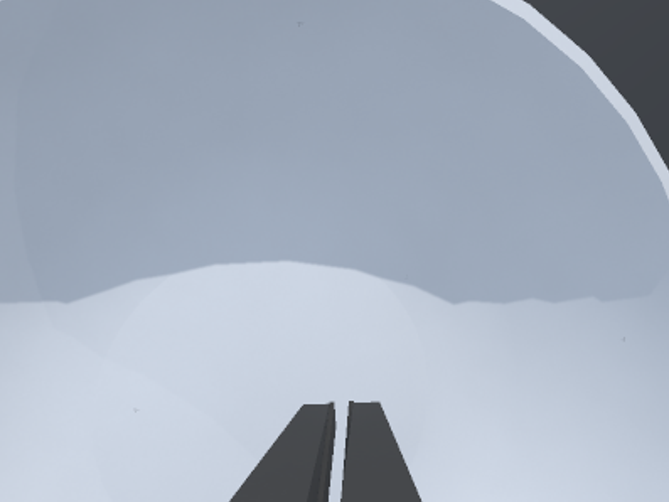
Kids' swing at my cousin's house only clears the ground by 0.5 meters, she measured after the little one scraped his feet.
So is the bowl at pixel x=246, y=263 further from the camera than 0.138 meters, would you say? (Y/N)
Y
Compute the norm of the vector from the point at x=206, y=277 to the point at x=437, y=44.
0.07 meters
